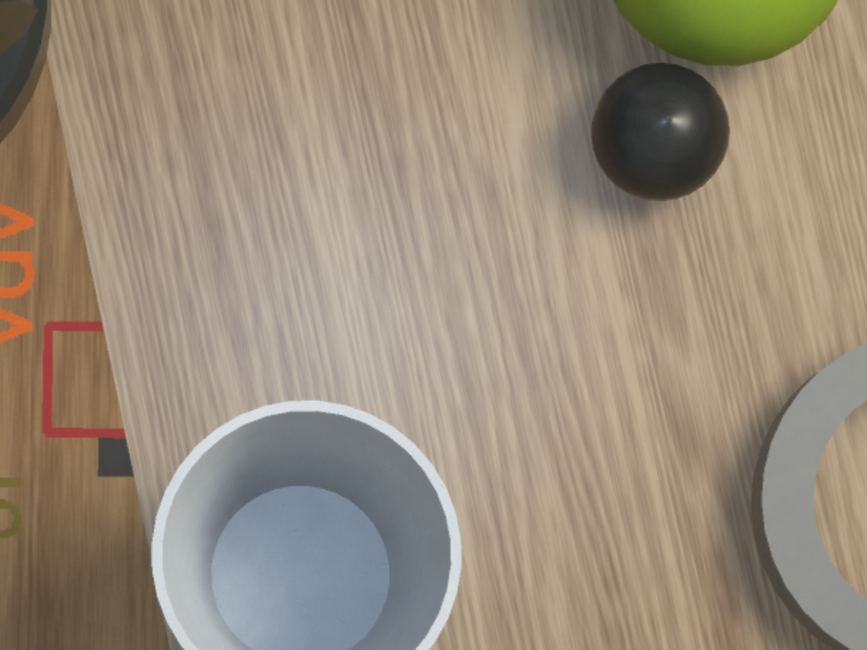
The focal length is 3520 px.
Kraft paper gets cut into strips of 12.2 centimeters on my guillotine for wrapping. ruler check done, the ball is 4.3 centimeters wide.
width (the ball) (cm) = 4.3
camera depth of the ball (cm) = 109.8
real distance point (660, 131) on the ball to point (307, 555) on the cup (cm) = 17.4
